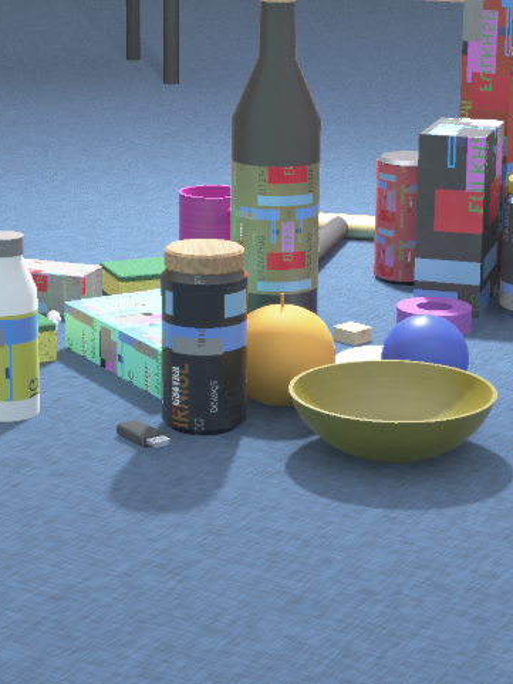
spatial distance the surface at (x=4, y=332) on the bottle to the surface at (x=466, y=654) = 47.6 cm
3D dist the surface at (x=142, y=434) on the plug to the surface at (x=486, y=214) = 47.7 cm
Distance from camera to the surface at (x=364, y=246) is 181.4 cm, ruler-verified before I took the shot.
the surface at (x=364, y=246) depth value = 181.4 cm
